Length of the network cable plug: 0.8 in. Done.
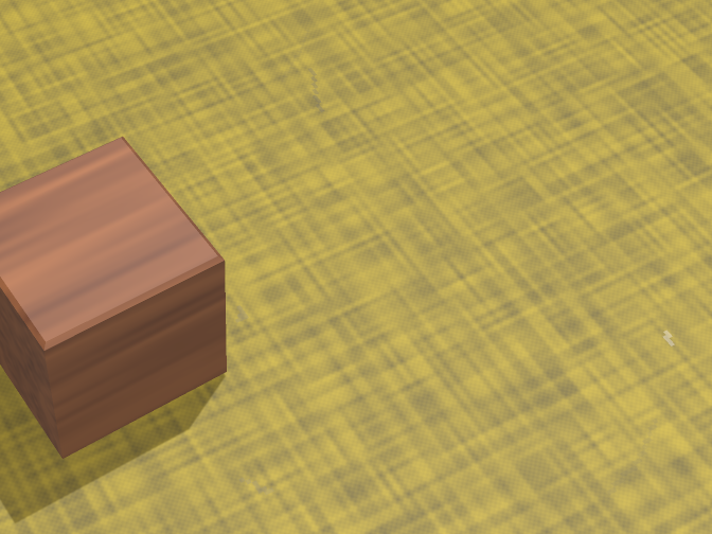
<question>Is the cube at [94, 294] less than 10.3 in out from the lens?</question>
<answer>Yep</answer>
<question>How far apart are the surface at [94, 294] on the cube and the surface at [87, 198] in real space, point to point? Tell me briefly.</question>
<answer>It's about 0.7 in.</answer>
